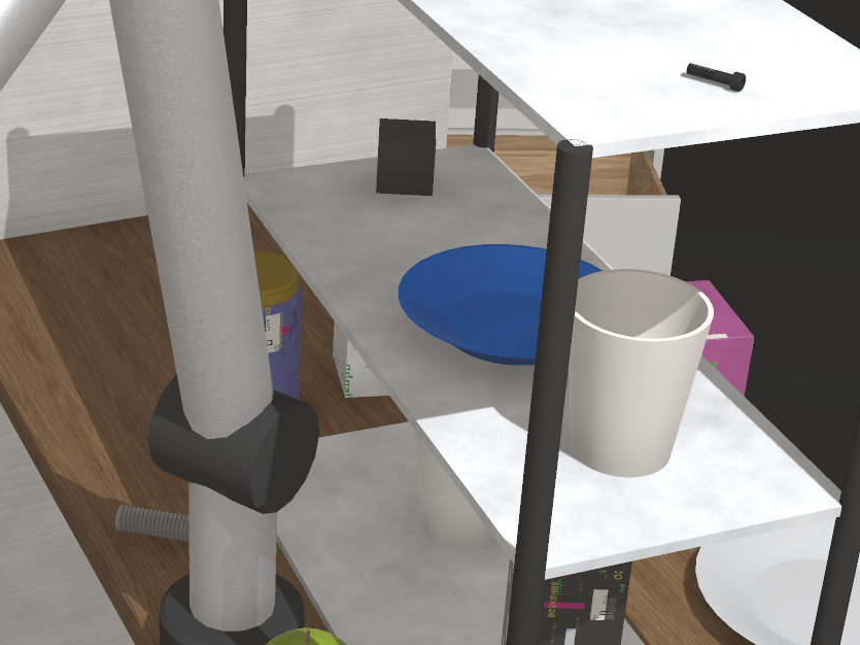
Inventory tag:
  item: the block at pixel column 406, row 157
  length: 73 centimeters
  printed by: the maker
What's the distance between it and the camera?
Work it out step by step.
73 centimeters can't be right, so I'll go by the picture.
Physical size ≈ 5.7 cm
Opposite edges: (404, 194), (408, 119)
Size in pixels = √((408 − 404)² + (194 − 119)²) = 75 px
Focal length ≈ 1920 px
Distance from the camera = focal length × physical size / size in pixels = 1920 × 5.7 / 75 = 145.9 cm
